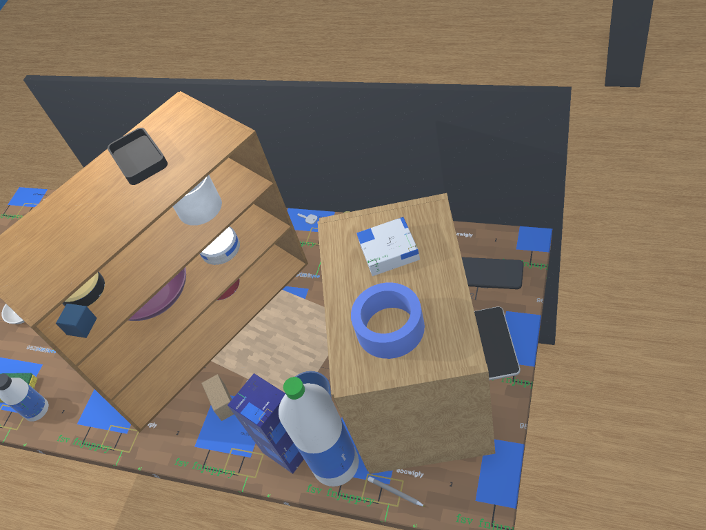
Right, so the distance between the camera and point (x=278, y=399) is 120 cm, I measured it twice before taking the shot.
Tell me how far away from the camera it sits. 120 cm
